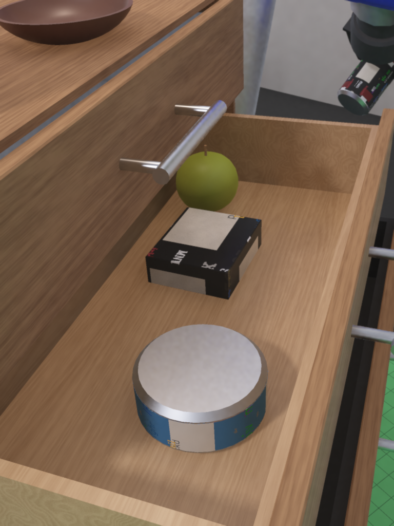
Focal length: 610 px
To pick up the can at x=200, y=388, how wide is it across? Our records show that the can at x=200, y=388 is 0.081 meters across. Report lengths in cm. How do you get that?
Actual size = 8.1 cm (given)
Answer: 8.1 cm
